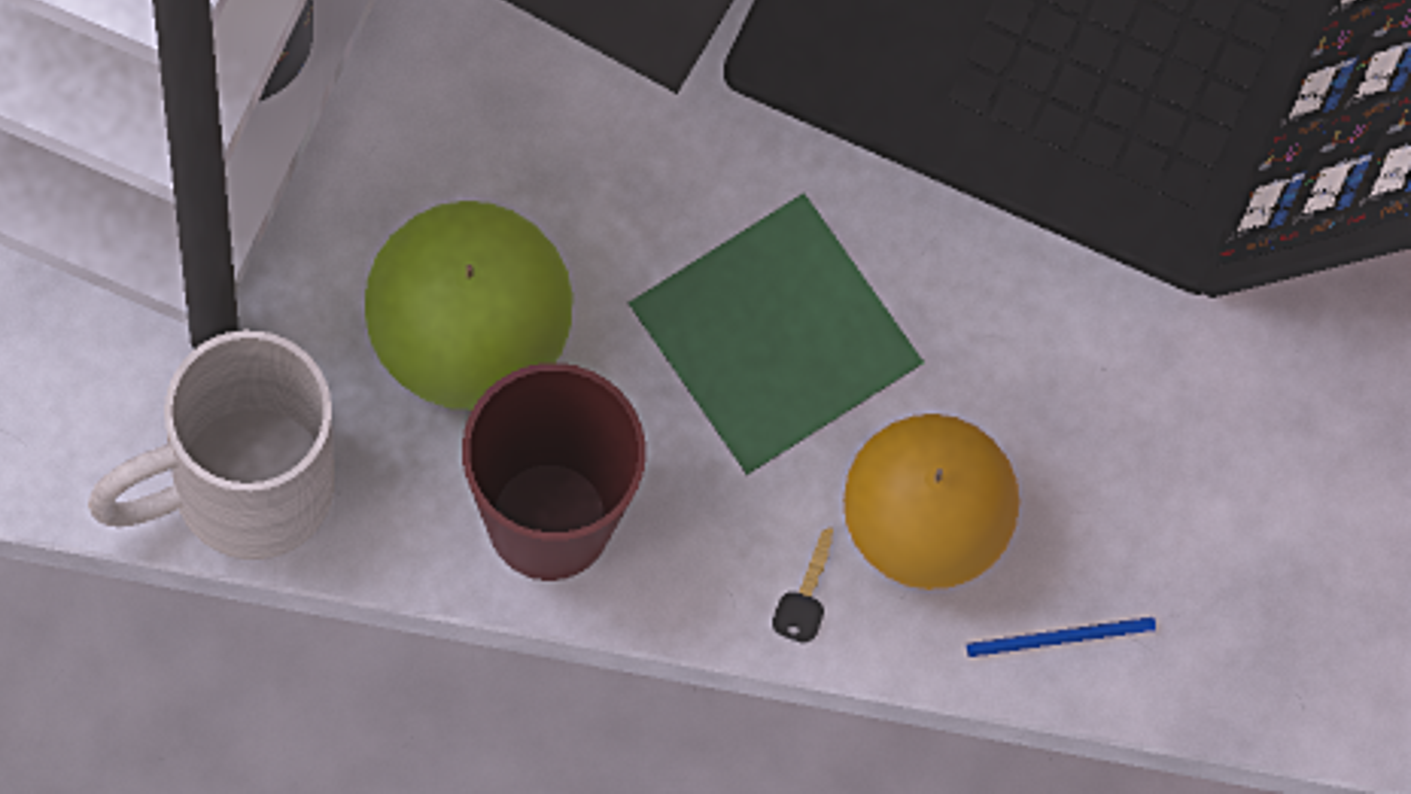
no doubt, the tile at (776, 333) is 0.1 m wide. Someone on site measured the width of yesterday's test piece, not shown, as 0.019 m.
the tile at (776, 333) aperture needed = 0.1 m
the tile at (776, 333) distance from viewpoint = 3 m
